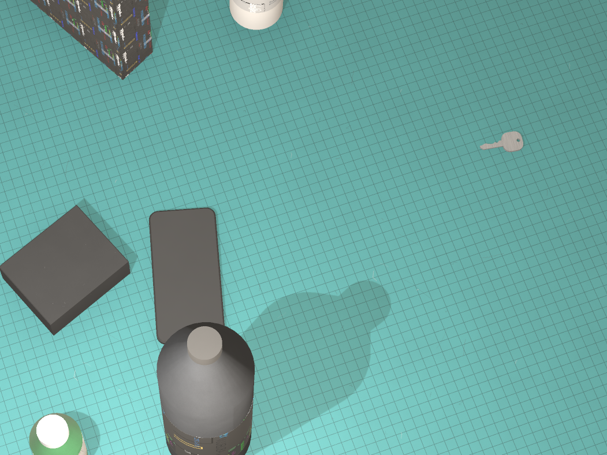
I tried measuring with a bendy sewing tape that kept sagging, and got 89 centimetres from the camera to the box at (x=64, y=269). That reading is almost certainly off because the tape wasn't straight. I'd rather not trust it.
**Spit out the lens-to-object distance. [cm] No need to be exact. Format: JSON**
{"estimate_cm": 176}

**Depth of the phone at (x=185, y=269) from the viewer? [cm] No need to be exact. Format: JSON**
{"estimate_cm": 180}

